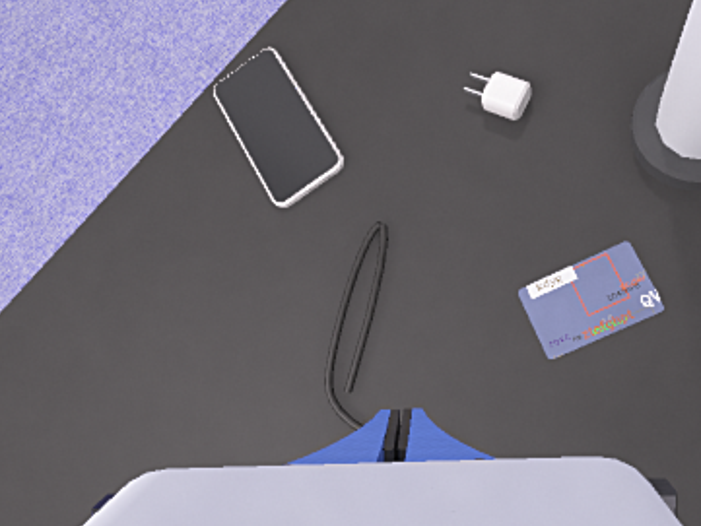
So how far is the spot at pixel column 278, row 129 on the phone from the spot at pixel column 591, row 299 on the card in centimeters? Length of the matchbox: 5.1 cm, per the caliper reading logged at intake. Approximately 29 centimetres
